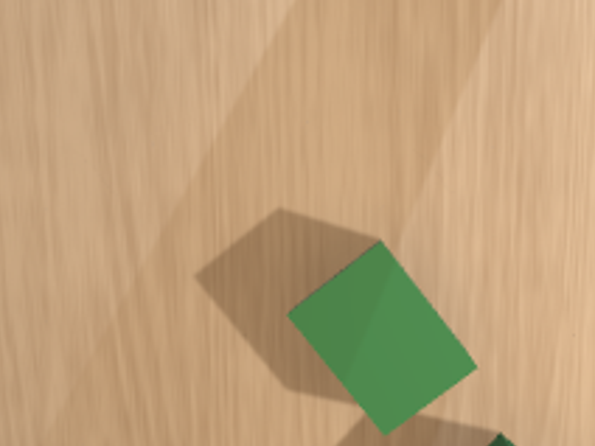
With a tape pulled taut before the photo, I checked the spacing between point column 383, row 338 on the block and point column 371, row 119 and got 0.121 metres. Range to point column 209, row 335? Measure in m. 0.327 metres
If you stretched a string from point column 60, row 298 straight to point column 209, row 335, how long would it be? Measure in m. 0.088 metres
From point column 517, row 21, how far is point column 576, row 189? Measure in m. 0.096 metres
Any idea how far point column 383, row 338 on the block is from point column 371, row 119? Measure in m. 0.121 metres
